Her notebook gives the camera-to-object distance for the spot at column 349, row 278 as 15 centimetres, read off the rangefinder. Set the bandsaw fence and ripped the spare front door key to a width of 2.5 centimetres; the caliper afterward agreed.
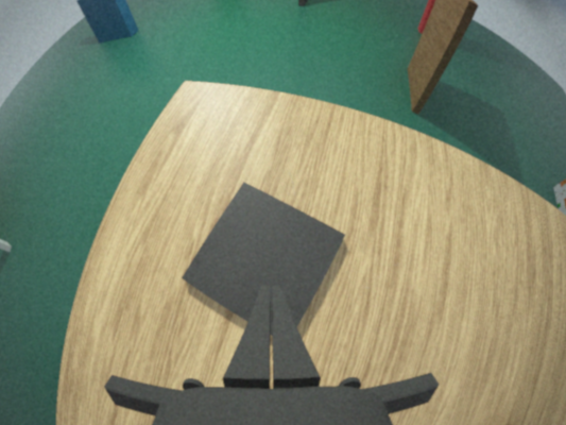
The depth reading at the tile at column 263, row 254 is 15 centimetres.
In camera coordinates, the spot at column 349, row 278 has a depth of 15 centimetres.
